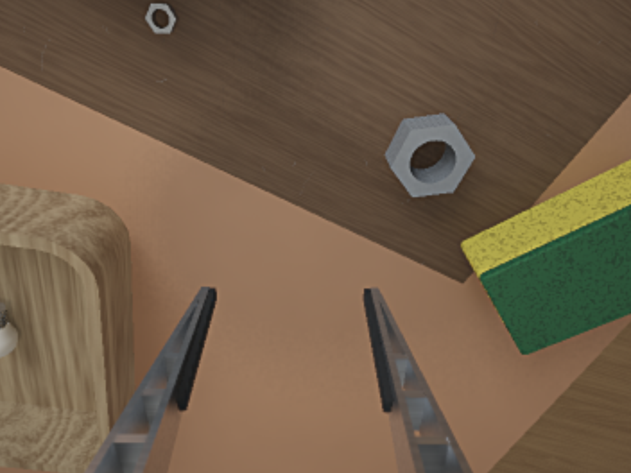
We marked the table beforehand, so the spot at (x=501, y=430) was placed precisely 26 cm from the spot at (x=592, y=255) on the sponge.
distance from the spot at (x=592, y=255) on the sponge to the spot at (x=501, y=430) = 26 cm
